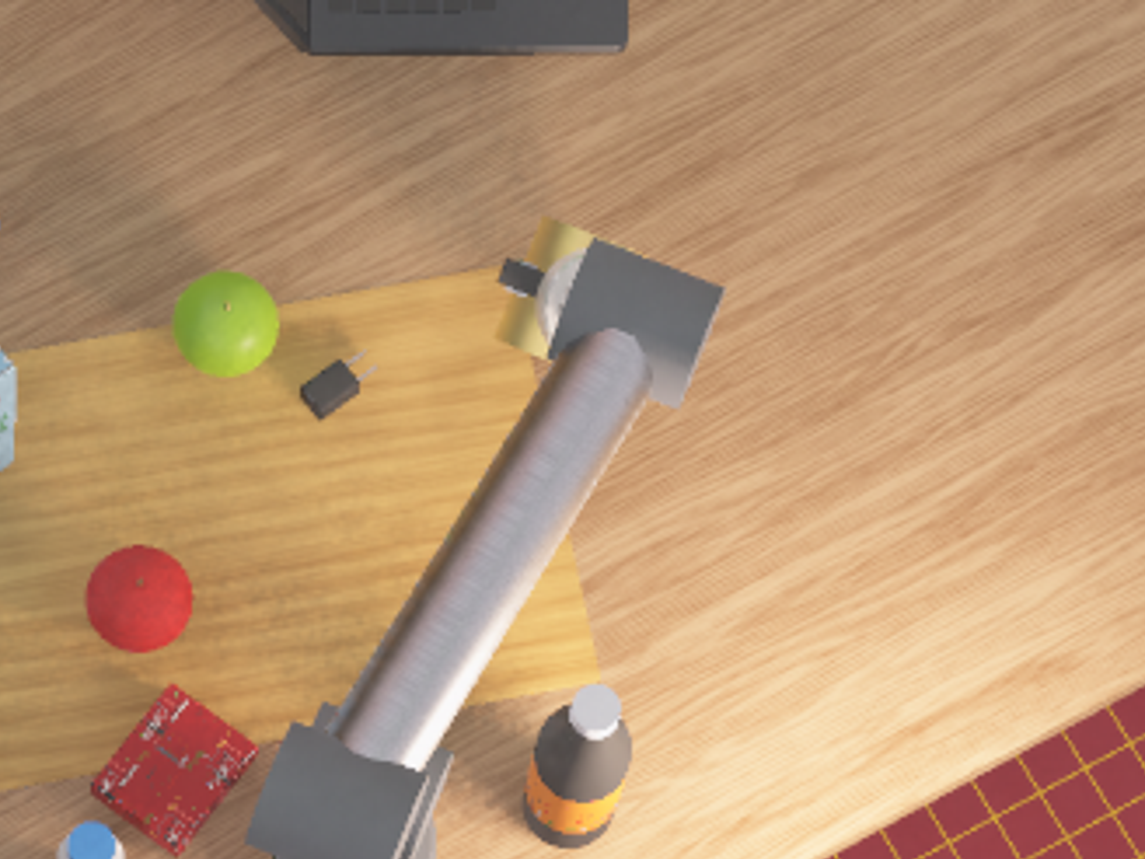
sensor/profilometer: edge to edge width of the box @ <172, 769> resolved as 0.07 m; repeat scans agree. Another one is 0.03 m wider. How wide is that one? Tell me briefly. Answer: Going by the figure you gave, it's 0.1 m.
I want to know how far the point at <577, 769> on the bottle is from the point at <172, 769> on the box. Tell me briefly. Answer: Straight line: 0.28 m.
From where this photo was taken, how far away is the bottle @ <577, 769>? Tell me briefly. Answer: Depth: 4.51 m.
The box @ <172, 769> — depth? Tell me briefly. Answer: It's 4.64 m away.
